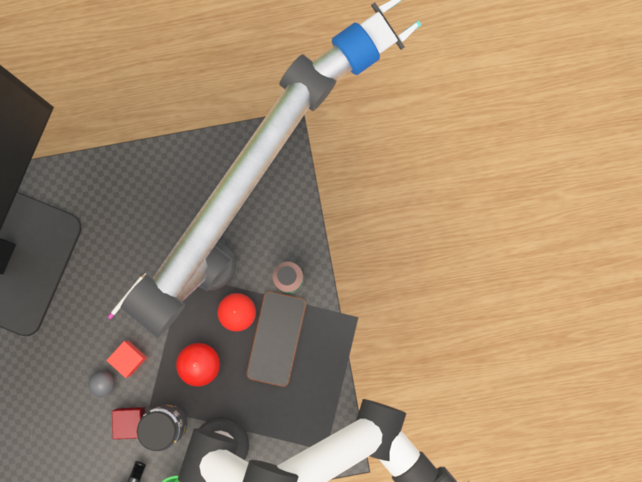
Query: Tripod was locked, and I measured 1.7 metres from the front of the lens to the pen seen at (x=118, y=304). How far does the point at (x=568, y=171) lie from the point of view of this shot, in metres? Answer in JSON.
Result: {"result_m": 2.49}
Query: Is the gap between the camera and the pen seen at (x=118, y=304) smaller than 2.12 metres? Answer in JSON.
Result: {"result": true}
